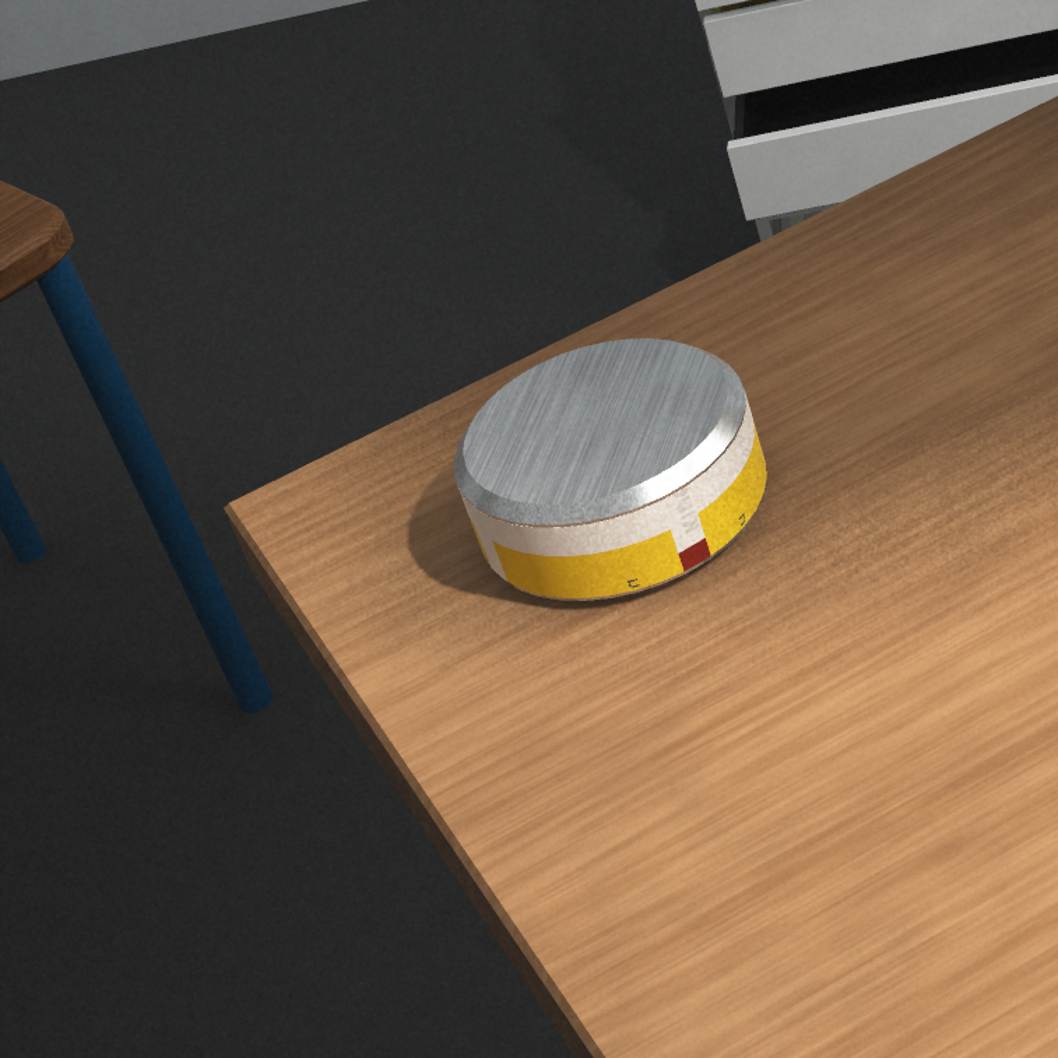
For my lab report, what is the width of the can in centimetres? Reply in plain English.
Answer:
The width of the can is 8.3 cm.
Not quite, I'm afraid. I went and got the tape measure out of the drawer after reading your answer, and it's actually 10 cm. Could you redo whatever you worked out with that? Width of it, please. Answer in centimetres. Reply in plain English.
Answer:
Width-wise, the can comes in at 10 cm.
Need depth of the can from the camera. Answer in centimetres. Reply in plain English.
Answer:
The camera is separated from the can by 83.5 cm.
